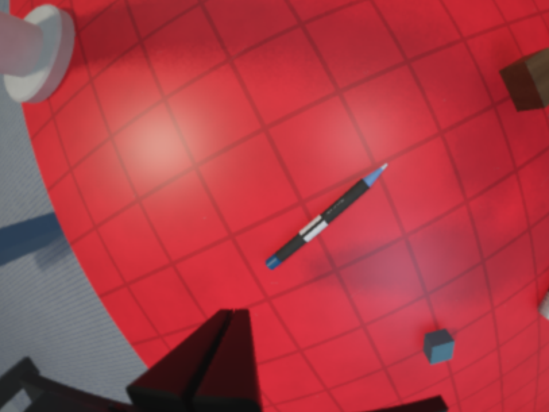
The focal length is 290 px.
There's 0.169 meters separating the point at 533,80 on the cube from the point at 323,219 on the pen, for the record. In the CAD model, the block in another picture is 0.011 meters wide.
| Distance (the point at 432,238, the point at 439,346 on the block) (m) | 0.084 |
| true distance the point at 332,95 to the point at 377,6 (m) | 0.073 |
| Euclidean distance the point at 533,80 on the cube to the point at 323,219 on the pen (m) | 0.169 |
